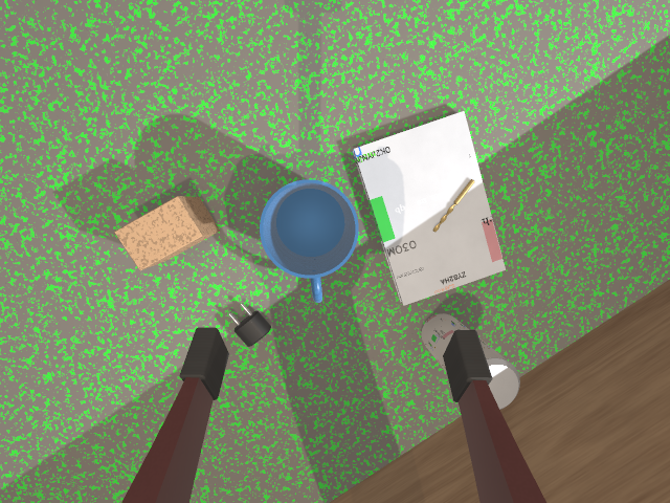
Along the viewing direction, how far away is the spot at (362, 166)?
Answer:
384 millimeters
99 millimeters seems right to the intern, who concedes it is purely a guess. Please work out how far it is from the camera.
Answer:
384 millimeters
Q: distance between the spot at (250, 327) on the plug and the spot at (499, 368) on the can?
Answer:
267 millimeters
